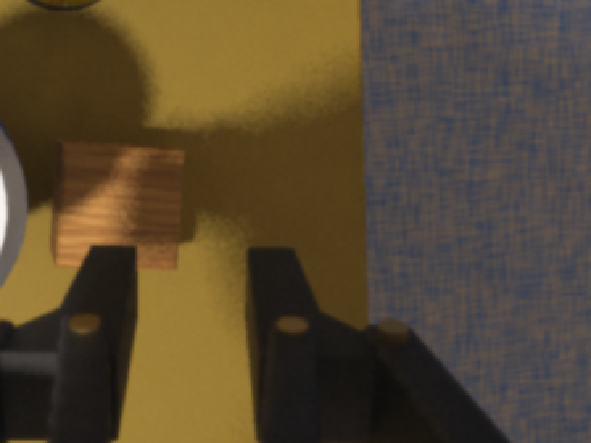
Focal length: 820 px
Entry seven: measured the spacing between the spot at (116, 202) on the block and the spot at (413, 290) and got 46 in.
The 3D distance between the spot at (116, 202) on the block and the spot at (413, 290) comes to 46 in.
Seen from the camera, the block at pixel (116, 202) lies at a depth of 12 in.
